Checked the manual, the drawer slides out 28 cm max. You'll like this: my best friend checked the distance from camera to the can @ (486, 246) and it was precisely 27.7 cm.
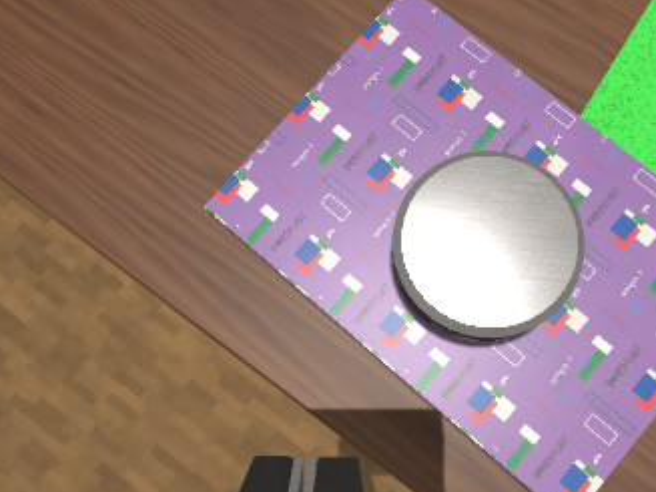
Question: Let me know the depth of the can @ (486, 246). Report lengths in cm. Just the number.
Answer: 27.7

